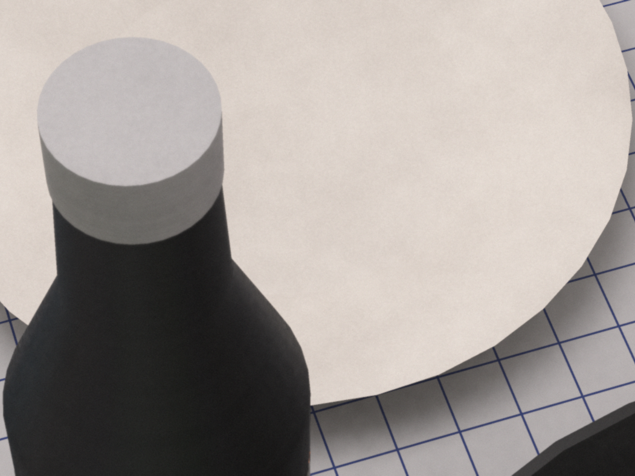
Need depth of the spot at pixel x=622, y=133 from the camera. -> 64.9 cm
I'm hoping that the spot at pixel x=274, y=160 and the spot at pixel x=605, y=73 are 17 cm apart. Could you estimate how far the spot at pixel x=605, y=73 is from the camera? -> 66.2 cm
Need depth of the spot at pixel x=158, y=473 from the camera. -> 44.1 cm
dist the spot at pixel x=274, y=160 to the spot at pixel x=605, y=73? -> 9.4 cm
